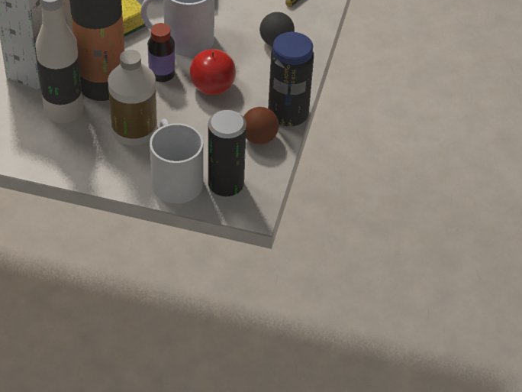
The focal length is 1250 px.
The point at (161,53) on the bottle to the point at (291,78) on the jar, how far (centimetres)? Approx. 22 centimeters.
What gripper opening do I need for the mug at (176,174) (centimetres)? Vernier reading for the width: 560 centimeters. That 560 centimeters doesn't fit this picture. I'd estimate 7 centimeters.
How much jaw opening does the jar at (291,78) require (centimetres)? Approx. 6 centimeters.
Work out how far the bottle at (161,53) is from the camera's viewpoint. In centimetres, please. Approx. 192 centimeters.
